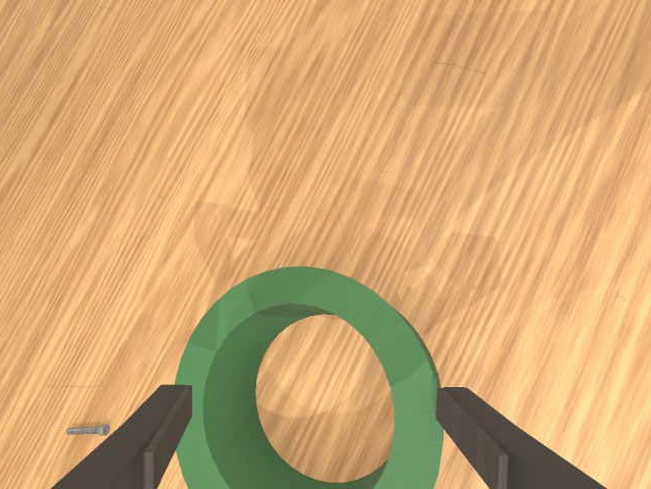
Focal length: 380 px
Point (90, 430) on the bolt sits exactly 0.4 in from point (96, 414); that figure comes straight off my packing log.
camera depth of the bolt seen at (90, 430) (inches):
8.7
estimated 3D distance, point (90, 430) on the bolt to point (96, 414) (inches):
0.4
